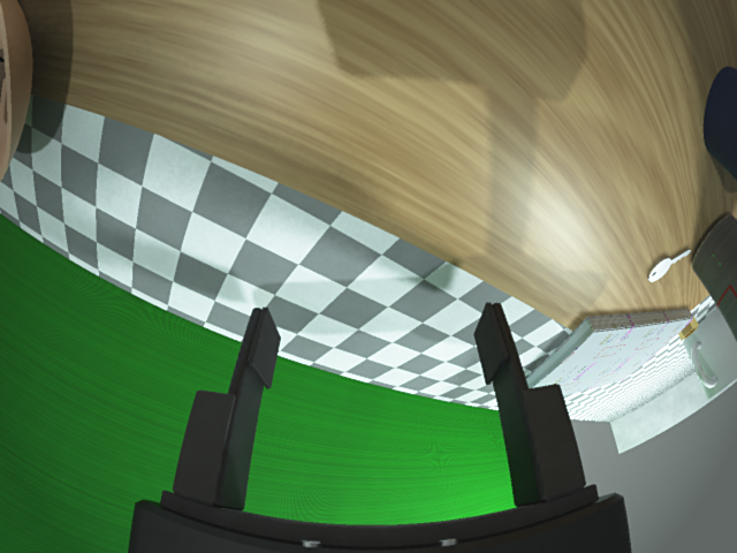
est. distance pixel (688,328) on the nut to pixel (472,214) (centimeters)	33.5
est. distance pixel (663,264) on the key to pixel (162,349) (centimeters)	49.7
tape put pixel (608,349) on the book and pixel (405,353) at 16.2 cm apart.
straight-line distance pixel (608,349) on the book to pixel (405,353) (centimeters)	16.2
